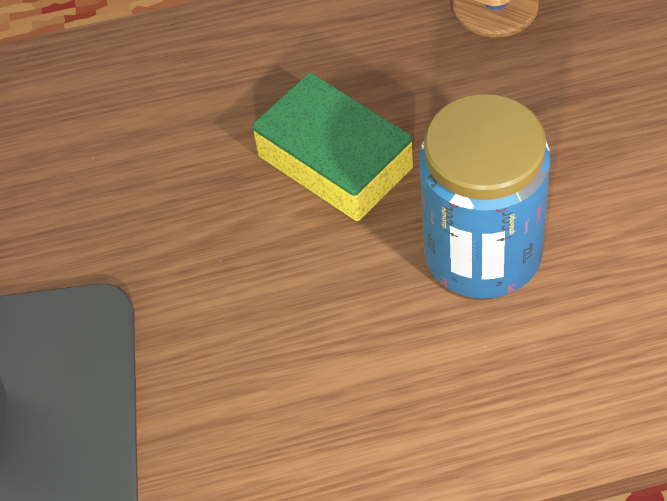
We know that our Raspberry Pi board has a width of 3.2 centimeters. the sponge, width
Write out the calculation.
Distance ≈ 108.2 cm
Opposite edges: (305, 186), (360, 103)
Span in the image = √((360 − 305)² + (186 − 103)²) = 100 px
Focal length ≈ 1410 px
Actual span = distance × span in the image ÷ focal length = 108.2 × 100 ÷ 1410 = 7.7 cm
